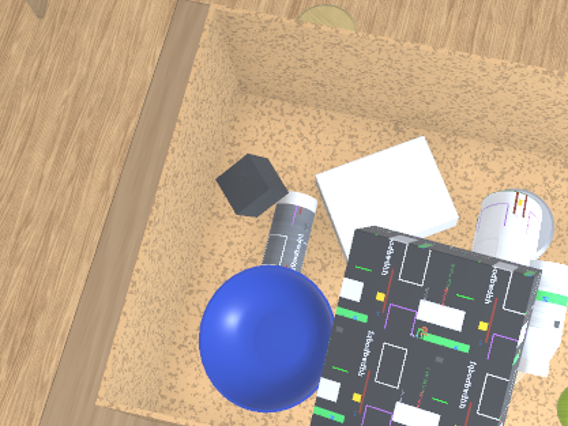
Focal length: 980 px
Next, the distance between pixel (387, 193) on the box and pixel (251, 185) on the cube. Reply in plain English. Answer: Roughly 154mm.
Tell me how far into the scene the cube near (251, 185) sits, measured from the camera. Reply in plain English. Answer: Maybe 1061mm.
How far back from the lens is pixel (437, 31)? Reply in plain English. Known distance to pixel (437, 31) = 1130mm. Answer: Depth: 1130mm.
